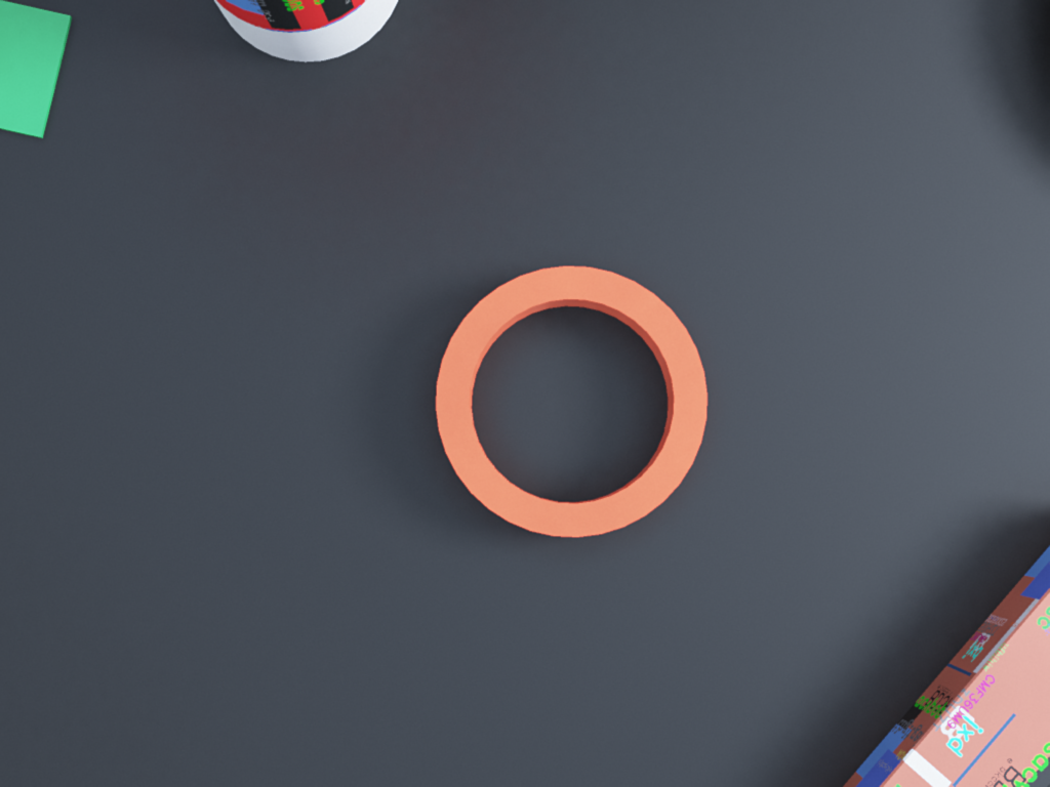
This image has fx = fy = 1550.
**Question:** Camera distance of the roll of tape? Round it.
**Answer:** 57 cm

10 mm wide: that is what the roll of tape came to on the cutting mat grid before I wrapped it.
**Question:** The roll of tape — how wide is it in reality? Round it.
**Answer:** 10 mm can't be right. It looks like about 10 cm.

